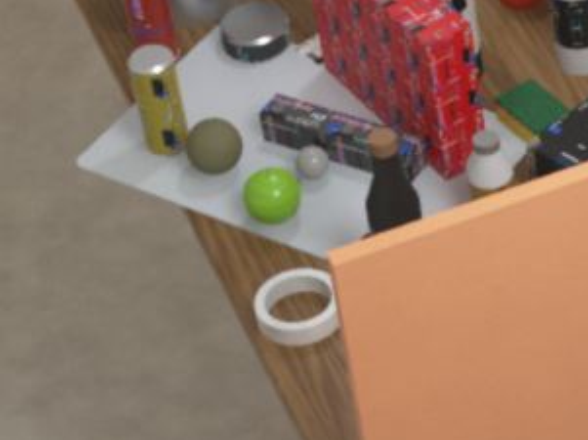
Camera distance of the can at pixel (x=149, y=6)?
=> 13.1 ft
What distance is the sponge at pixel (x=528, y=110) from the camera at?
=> 12.8 ft
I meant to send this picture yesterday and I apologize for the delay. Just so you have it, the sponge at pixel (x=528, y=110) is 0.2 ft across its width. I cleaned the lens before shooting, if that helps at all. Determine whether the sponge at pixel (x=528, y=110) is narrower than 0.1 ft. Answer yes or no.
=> no
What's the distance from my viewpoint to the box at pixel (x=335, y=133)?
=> 12 ft
